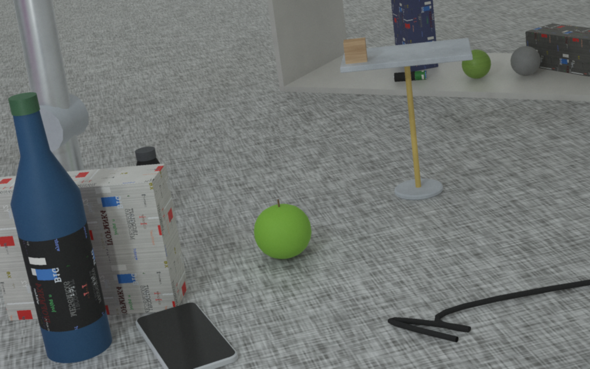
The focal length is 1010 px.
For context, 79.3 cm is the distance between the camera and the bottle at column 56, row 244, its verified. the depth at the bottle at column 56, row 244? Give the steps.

Depth: about 79.3 cm (from the question)
No estimate is needed, so the answer is 79.3 cm.
